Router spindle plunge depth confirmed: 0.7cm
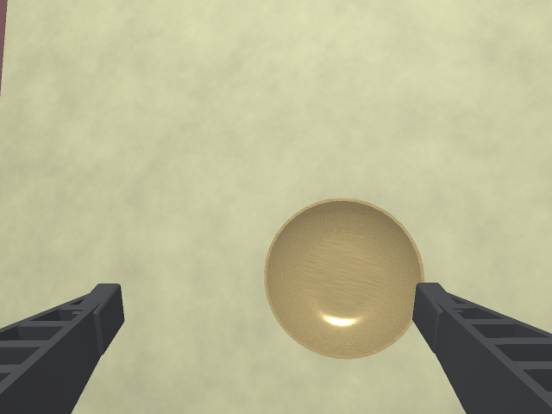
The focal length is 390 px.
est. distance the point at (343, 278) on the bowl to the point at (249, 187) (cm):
15.3
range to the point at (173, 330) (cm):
46.3
